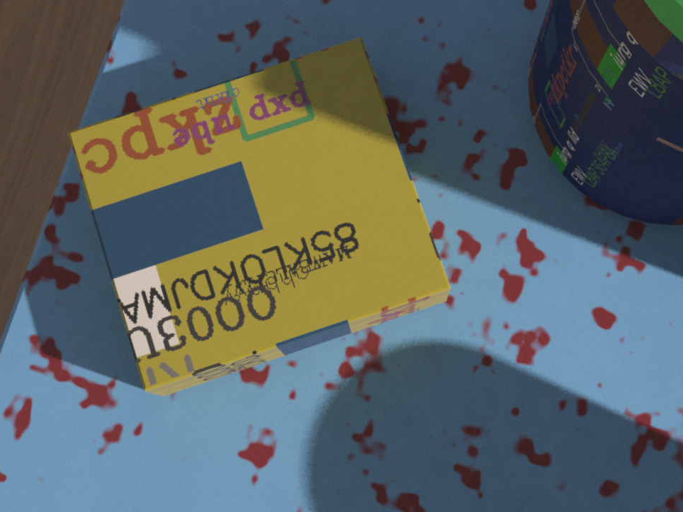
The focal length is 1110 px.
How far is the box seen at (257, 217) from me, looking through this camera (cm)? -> 31.1 cm.
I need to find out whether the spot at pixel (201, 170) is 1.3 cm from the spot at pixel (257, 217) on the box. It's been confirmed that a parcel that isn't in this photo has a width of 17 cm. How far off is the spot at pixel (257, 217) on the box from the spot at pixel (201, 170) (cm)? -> 2.1 cm.
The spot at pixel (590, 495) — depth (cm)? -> 32 cm.
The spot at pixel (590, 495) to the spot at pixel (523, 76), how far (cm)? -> 12.8 cm.
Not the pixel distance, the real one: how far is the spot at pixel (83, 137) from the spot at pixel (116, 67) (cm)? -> 4.1 cm.
